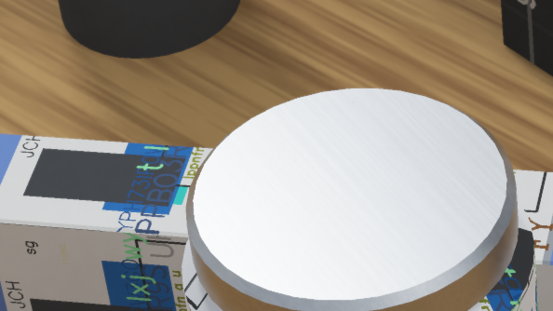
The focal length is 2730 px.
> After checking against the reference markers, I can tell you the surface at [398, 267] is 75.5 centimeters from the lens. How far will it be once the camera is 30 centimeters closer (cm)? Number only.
45.5
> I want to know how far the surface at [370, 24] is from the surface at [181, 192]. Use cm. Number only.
17.9
